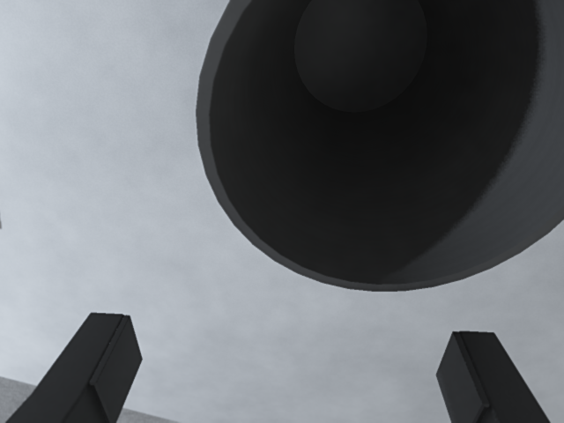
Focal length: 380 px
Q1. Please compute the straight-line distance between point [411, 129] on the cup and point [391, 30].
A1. 4.5 centimeters.

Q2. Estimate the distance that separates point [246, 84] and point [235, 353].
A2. 25.6 centimeters.

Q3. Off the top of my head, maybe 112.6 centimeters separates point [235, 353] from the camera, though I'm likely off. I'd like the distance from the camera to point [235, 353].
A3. 31.1 centimeters.

